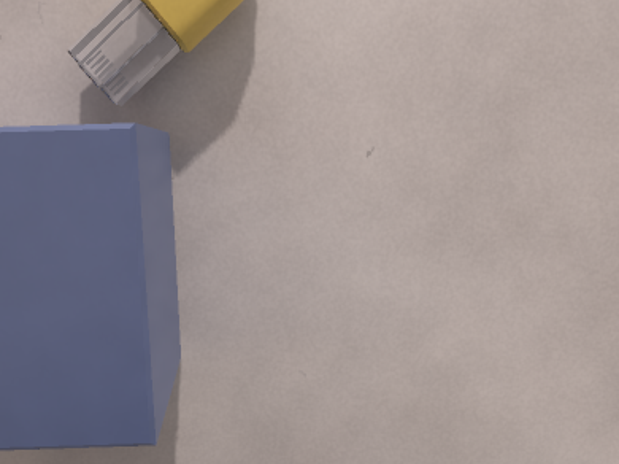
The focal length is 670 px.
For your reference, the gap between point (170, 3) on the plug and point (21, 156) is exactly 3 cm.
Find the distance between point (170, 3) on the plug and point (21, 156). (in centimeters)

3

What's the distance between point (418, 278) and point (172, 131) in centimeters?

4.1

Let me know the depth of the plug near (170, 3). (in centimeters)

8.1

